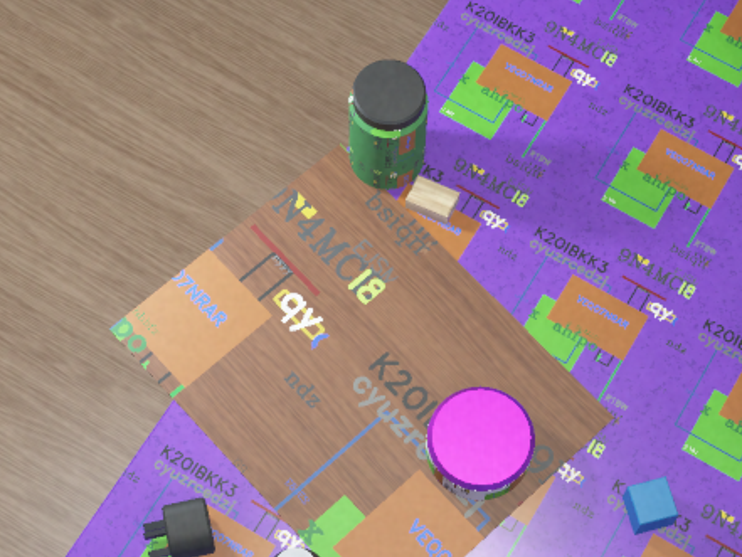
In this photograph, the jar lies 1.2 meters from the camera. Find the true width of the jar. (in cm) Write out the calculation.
Distance ≈ 120.0 cm, as given
Endpoints: (350, 124), (426, 124)
Size in pixels = 426 - 350 = 76 px
Focal length ≈ 1820 px
True size = distance · size in pixels / focal length = 120.0 · 76 / 1820 = 5.0 cm
